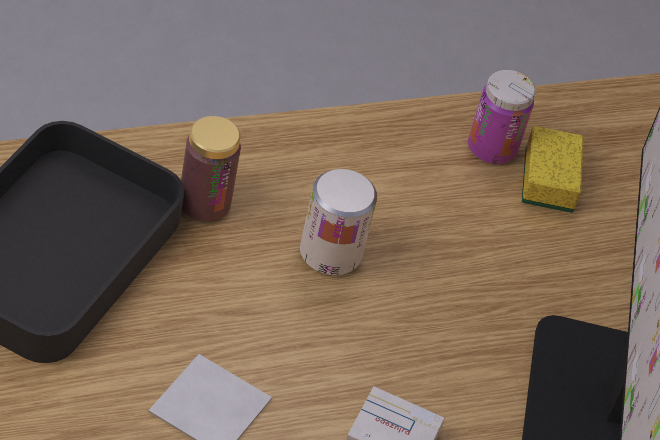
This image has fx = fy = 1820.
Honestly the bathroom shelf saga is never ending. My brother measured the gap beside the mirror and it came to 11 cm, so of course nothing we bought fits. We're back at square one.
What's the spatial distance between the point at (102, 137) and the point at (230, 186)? Approximately 17 cm
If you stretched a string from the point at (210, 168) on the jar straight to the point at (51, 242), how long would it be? Approximately 20 cm
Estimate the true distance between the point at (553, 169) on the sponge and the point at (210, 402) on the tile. Approximately 55 cm
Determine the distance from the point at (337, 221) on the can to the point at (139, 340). Approximately 26 cm
